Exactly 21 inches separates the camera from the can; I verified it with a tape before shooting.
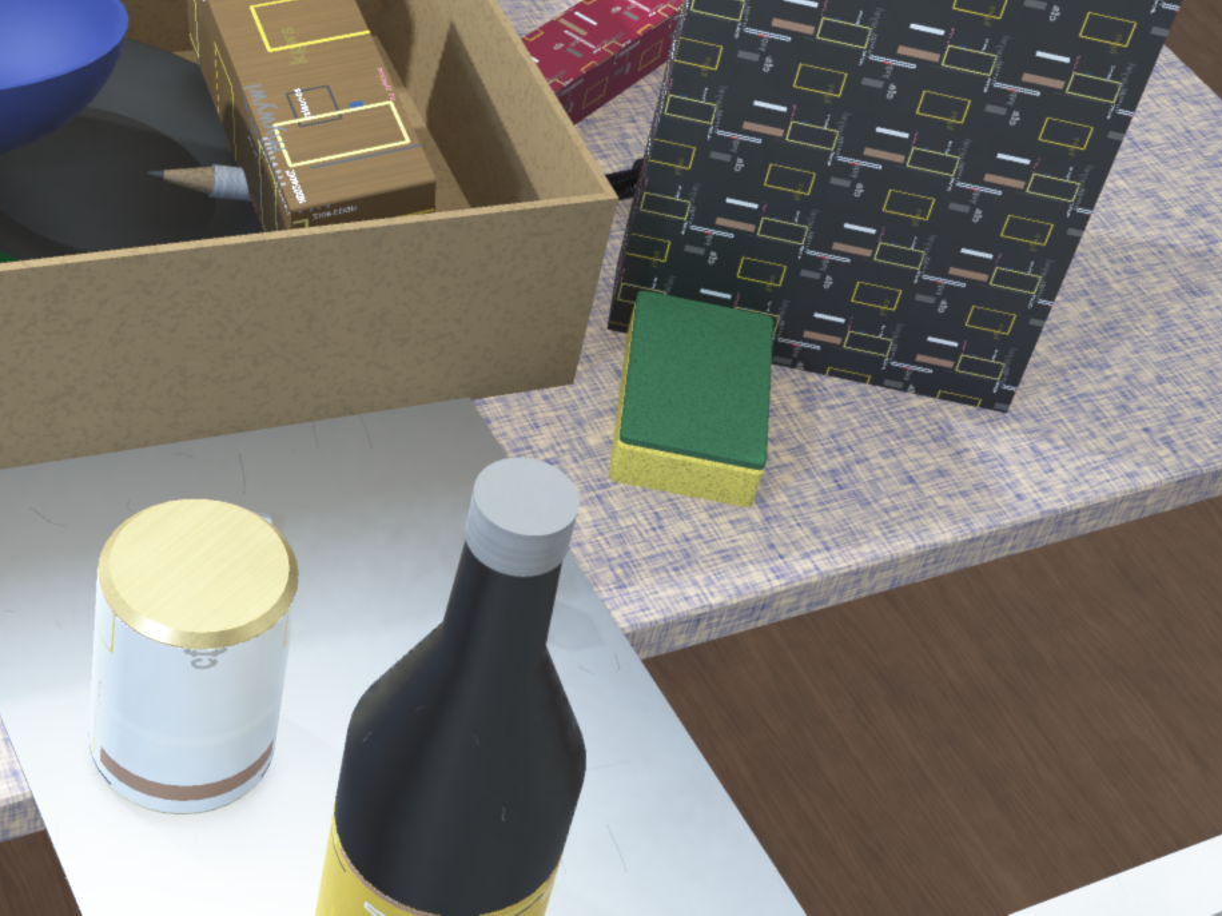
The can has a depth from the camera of 21 inches.
